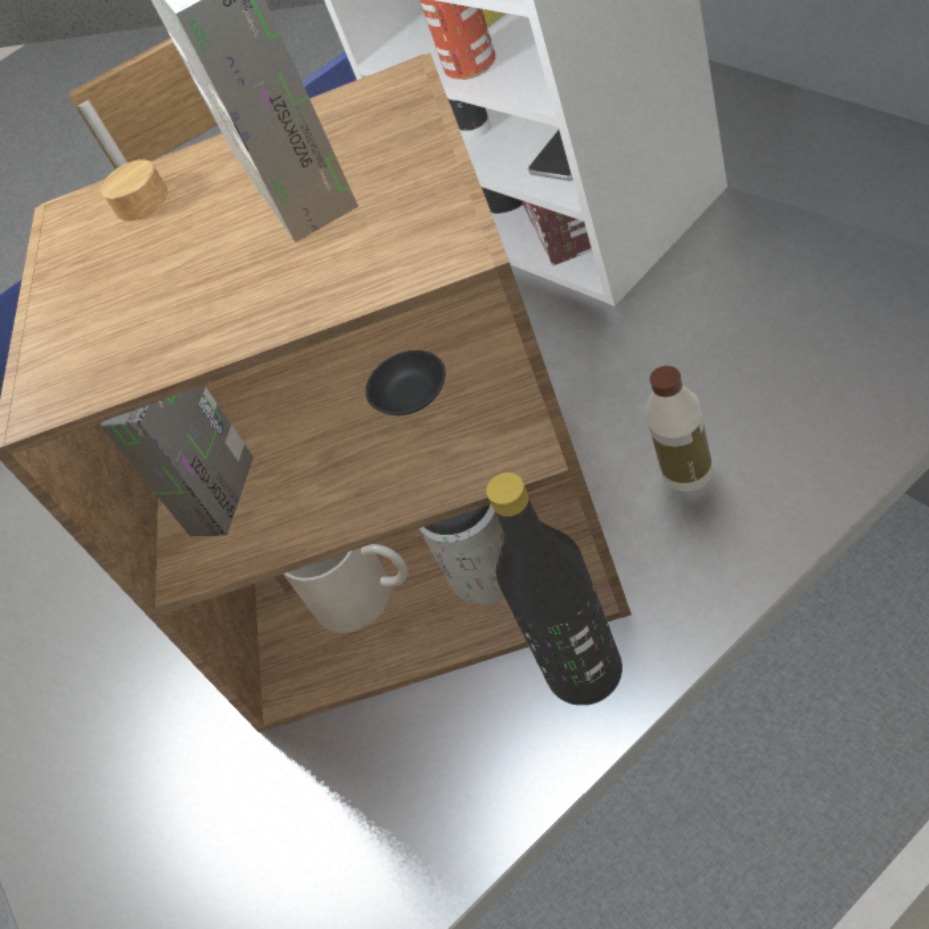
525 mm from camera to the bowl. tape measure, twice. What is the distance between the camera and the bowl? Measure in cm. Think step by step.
Distance = 52.5 cm (your figure)
No estimate is needed, so the answer is 52.5 cm.
